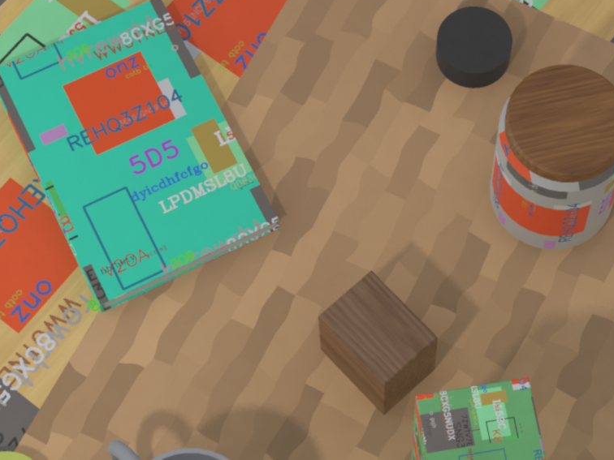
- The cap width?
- 5 centimetres
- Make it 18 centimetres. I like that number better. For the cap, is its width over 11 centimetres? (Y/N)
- N
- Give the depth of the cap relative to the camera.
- 139 centimetres
